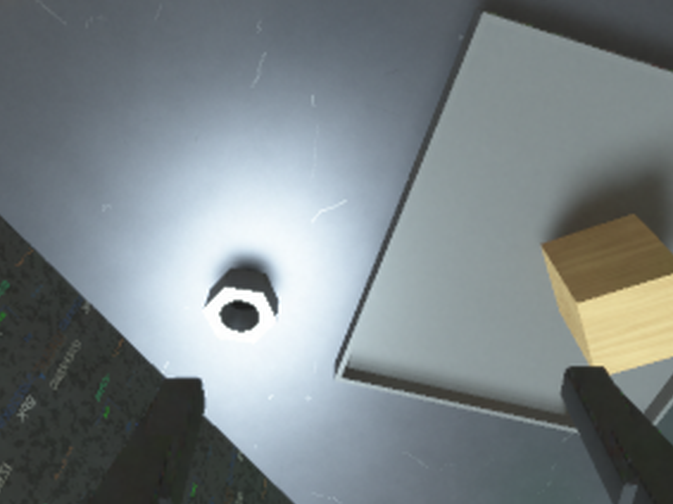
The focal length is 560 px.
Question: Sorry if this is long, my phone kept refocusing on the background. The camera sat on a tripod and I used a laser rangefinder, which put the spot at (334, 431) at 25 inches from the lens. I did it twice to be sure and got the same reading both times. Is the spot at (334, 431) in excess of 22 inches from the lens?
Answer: yes

